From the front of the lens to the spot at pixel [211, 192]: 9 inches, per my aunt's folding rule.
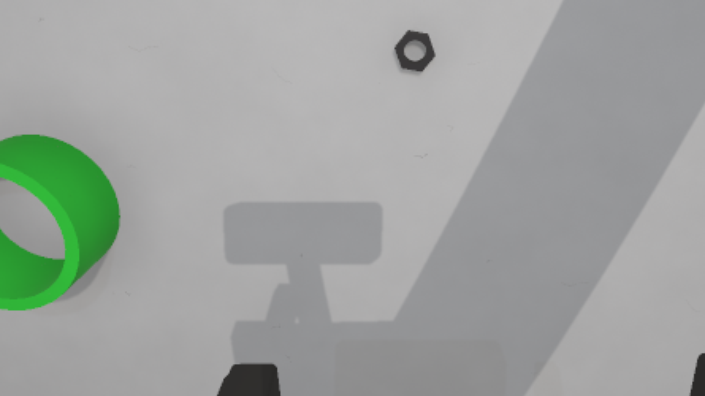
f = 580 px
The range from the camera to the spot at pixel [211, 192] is 9 inches.
